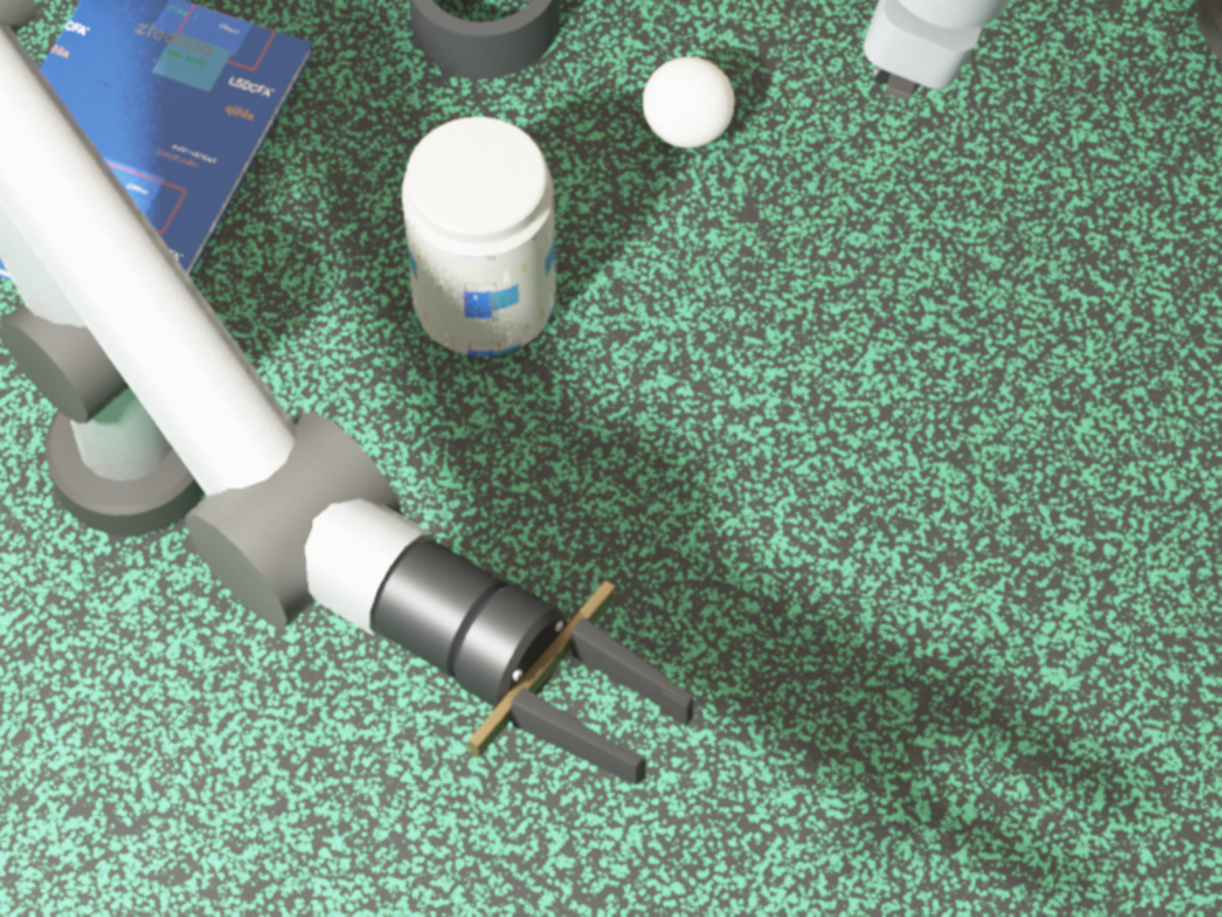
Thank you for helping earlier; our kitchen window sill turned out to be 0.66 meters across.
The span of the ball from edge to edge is 0.05 meters.
